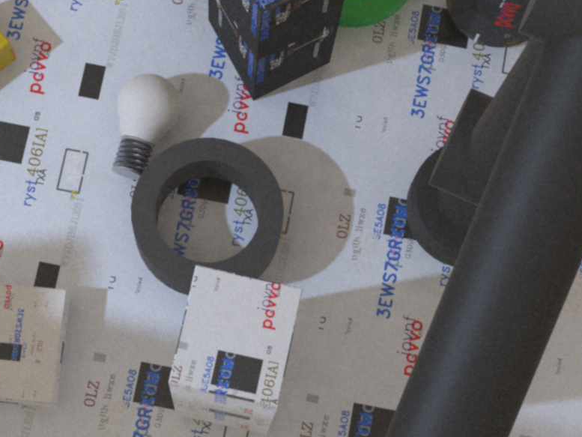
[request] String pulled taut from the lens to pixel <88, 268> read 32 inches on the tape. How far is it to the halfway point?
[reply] 16 inches
